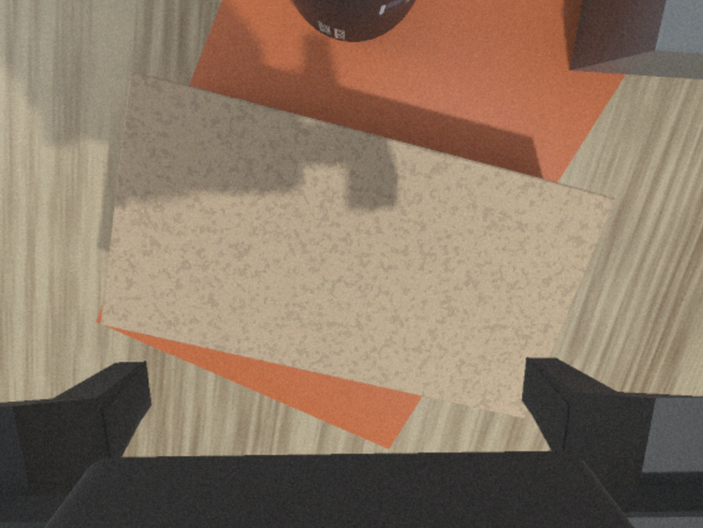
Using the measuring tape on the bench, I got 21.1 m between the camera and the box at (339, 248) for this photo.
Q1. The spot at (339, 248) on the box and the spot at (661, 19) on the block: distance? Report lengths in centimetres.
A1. Around 16.3 centimetres

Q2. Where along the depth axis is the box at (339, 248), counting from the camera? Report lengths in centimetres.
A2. Roughly 21.1 centimetres. The 21.1 m figure must have the wrong number or unit.

